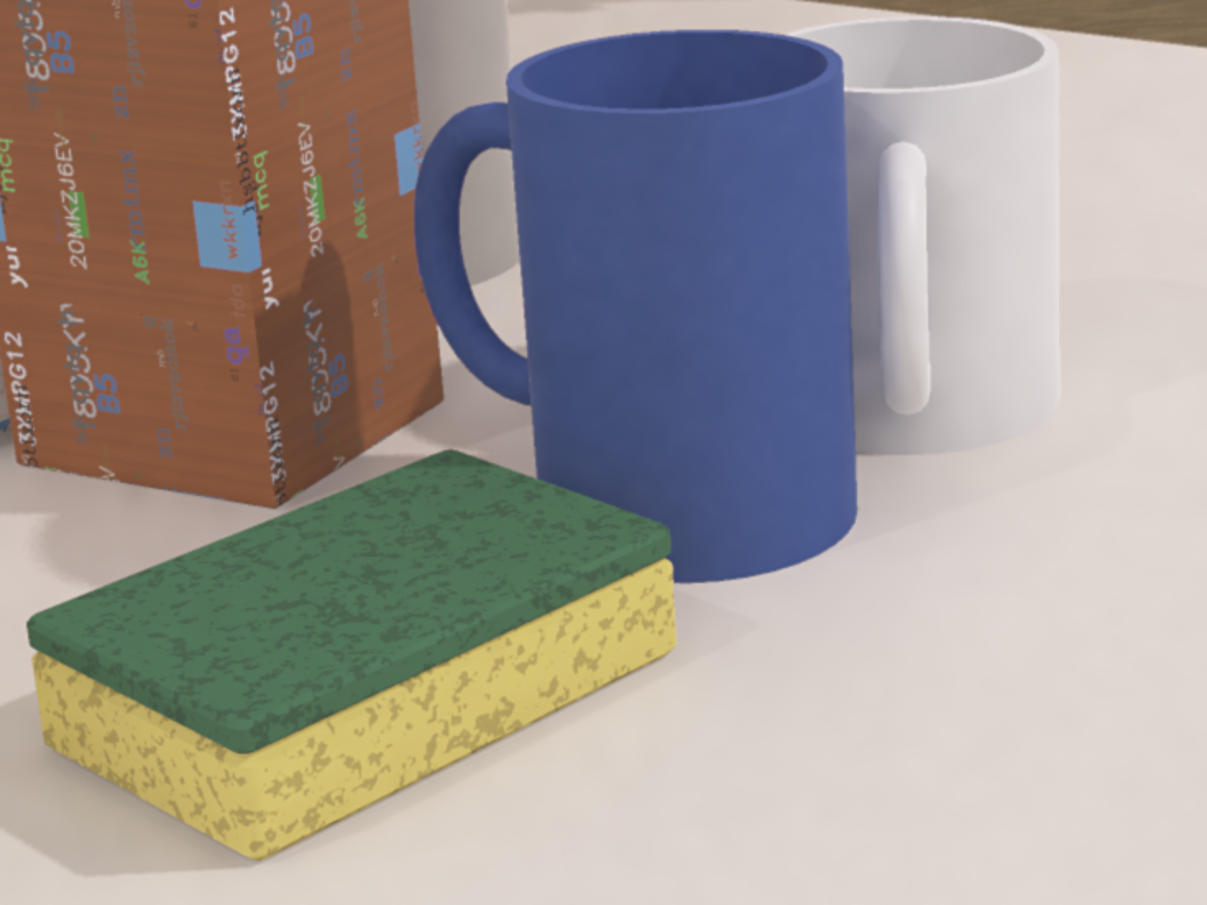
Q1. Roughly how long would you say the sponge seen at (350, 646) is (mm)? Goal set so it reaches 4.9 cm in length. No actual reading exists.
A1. 112 mm.

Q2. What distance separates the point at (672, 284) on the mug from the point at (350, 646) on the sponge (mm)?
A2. 100 mm.

